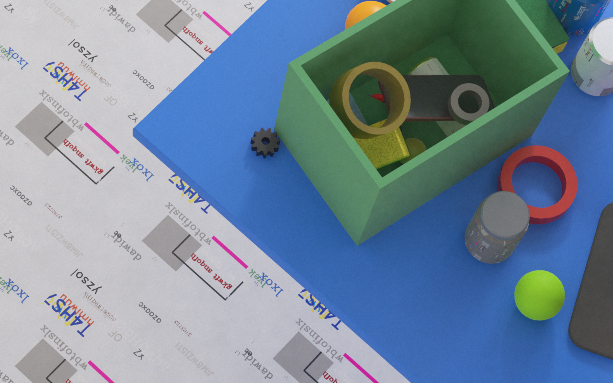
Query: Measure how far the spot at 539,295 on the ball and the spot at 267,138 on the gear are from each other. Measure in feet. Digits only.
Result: 1.4
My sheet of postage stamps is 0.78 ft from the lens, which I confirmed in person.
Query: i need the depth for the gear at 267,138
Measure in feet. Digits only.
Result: 7.9
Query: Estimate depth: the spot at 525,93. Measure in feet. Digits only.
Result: 7.3
